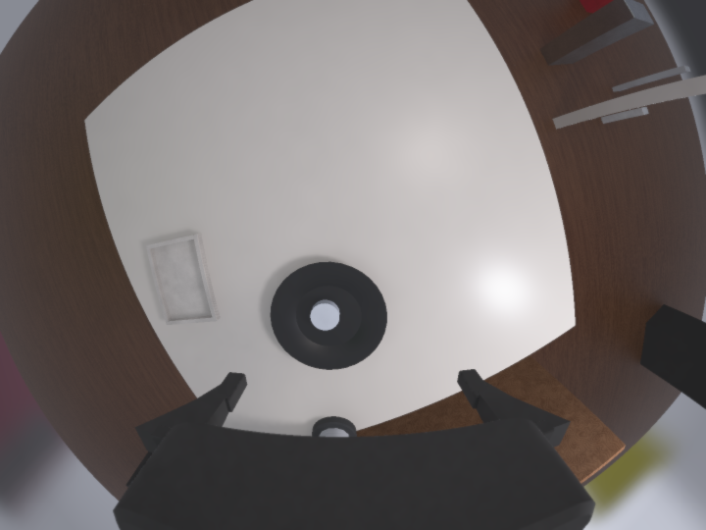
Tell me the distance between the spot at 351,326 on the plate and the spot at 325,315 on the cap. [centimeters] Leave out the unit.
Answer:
5.2
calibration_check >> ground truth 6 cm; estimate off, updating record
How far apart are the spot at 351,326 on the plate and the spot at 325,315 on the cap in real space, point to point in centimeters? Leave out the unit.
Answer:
6
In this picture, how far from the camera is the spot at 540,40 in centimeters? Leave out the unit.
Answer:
126.3
